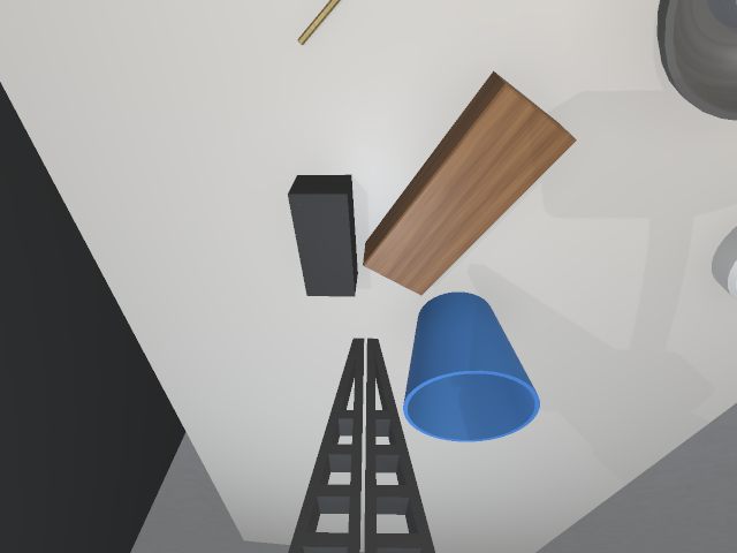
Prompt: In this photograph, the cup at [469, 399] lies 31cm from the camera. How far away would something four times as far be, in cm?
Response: 124 cm

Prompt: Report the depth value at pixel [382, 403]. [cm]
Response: approximately 11.1 cm

